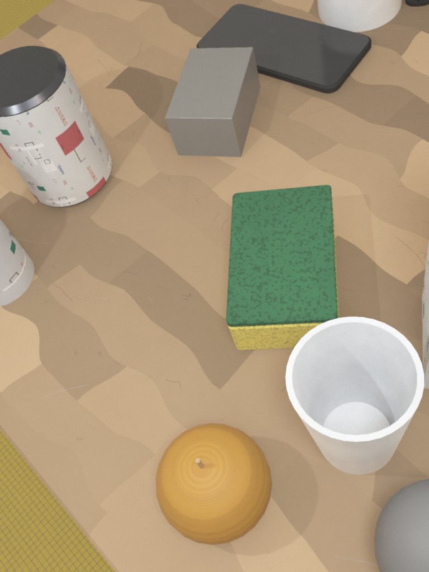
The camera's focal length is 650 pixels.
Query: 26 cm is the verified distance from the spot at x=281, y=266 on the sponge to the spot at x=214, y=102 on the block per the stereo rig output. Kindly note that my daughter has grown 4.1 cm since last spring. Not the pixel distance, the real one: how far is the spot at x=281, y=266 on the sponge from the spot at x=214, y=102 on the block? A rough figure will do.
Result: 26 cm.
